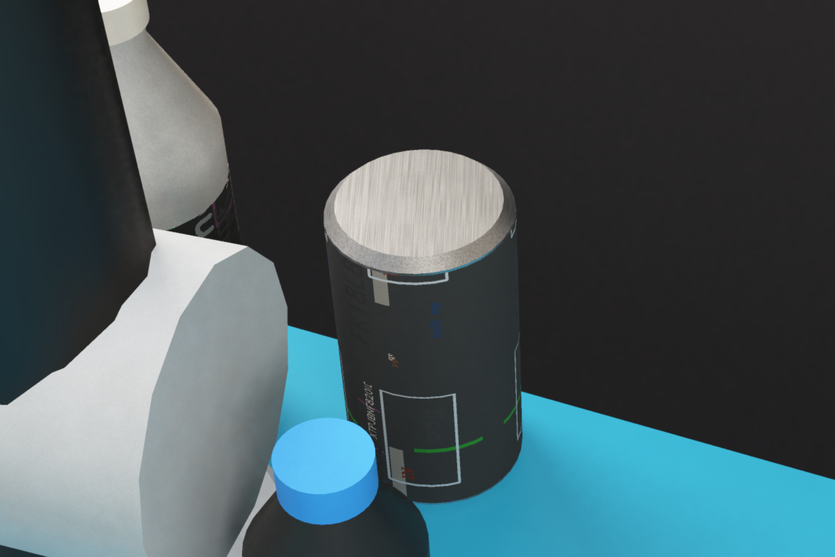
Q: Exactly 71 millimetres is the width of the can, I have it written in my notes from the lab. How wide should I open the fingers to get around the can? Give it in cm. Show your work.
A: Actual span ≈ 7.1 cm (as stated)
So the width is 7.1 cm.
